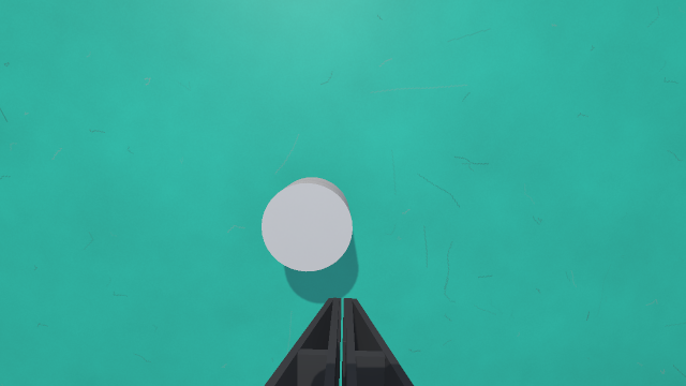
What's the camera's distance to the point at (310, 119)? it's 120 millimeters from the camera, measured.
Depth: 120 millimeters.
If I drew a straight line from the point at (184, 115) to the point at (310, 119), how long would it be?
I get 50 millimeters.
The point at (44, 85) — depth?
The camera is 116 millimeters from the point at (44, 85).
